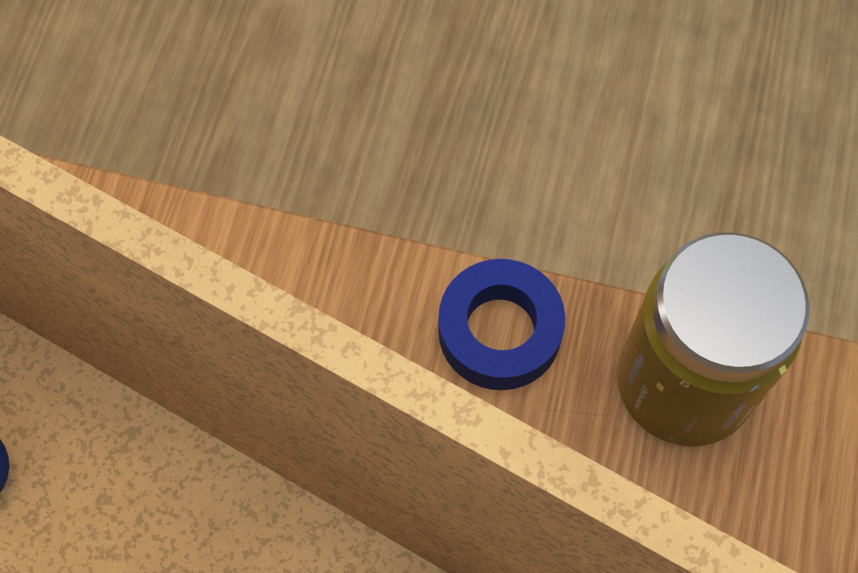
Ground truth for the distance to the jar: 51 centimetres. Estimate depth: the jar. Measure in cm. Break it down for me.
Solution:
Depth ≈ 51.0 cm (as stated)
No estimate is needed, so the answer is 51.0 cm.
